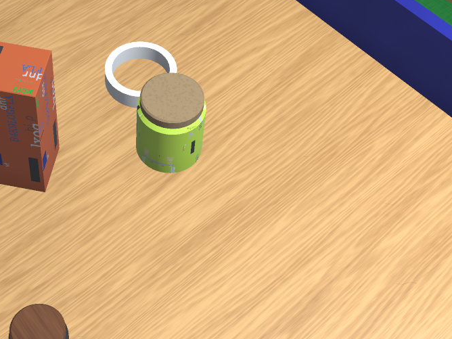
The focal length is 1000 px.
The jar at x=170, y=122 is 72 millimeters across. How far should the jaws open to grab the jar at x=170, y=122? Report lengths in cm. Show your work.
Real size ≈ 7.2 cm (from the question)
So the width is 7.2 cm.
